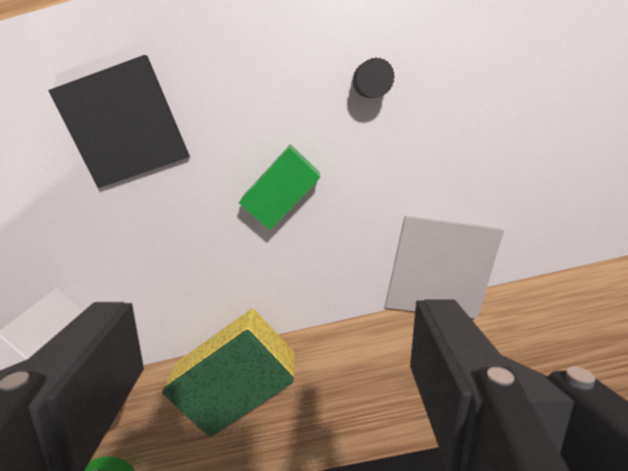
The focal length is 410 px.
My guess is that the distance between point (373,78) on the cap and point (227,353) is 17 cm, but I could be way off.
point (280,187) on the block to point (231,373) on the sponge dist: 14 cm.
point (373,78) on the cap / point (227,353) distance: 22 cm.
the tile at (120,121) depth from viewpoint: 28 cm.
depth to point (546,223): 31 cm.
